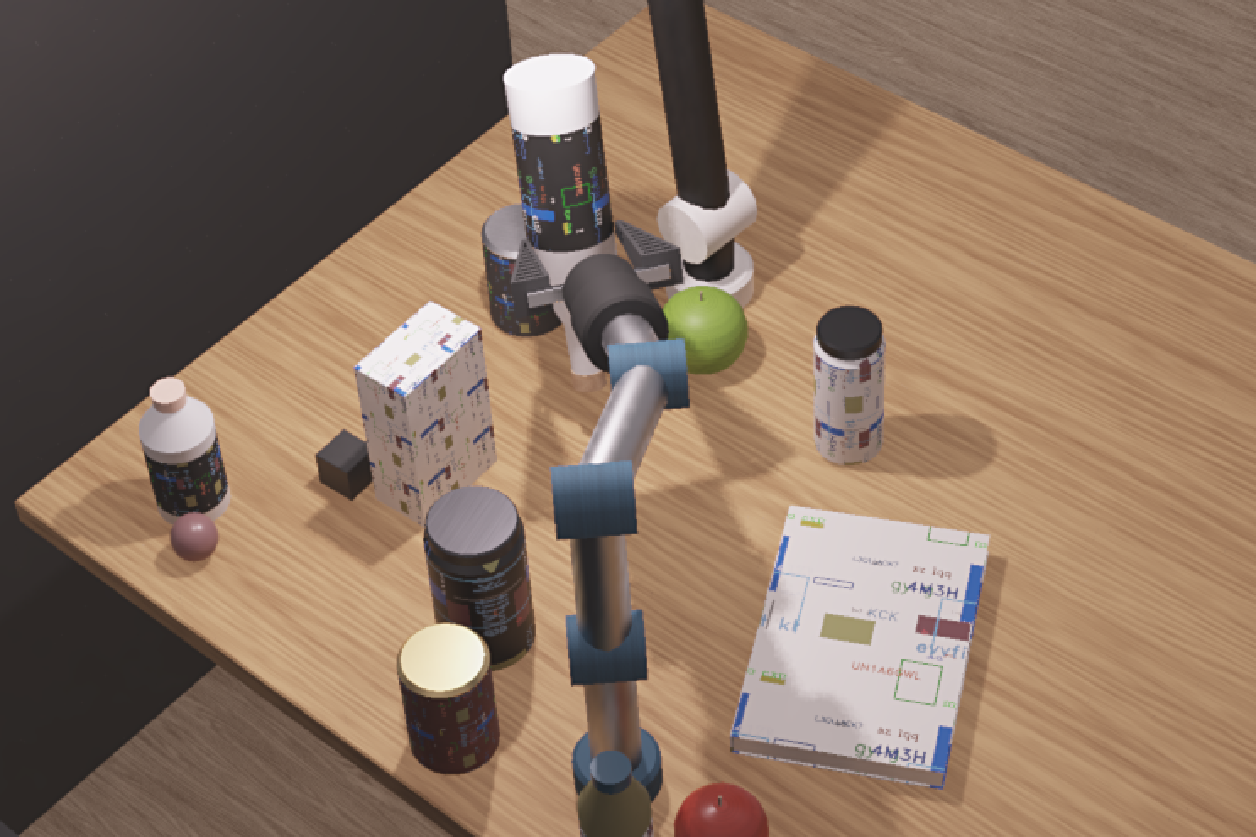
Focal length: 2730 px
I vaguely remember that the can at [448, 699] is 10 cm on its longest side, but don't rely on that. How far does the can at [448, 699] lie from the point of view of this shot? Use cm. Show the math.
True size ≈ 12.4 cm
Endpoints: (437, 624), (459, 773)
Size in the image = √((459 - 437)² + (773 - 624)²) = 151 px
Depth = focal length · true size / size in the image = 2730 · 12.4 / 151 = 224.2 cm
